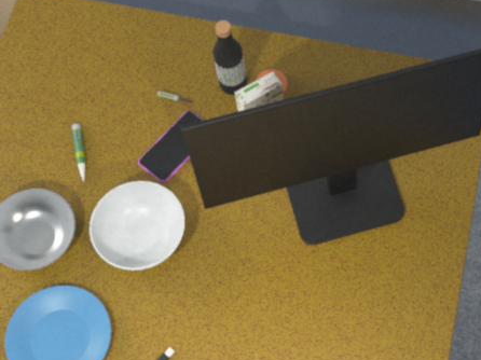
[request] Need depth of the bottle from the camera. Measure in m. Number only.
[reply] 2.27
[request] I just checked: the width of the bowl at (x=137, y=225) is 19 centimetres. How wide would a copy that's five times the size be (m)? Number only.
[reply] 0.95
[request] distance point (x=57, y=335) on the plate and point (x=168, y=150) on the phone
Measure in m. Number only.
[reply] 0.45
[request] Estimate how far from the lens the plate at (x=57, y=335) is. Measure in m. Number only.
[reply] 2.22
